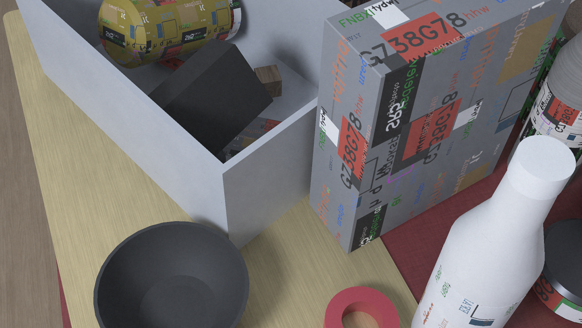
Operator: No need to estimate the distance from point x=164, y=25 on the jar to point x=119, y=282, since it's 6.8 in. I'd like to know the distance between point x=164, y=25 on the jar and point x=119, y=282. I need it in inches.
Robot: 6.8 in
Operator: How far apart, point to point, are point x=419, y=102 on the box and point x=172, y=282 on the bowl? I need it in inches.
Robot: 7.1 in
